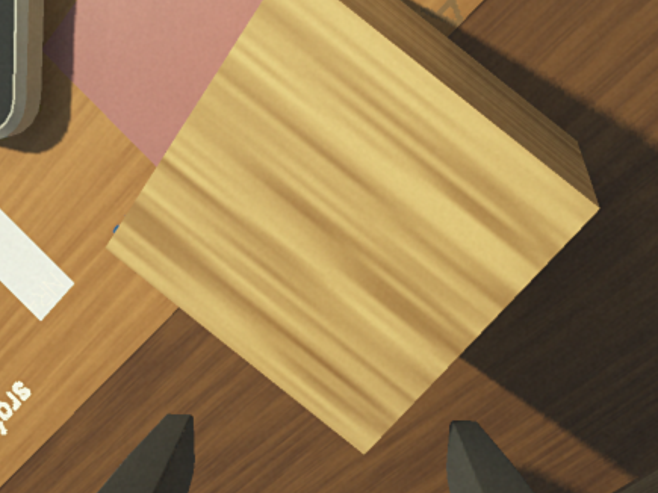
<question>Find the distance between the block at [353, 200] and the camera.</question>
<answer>Around 99mm</answer>
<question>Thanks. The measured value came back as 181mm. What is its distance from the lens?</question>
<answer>181mm</answer>
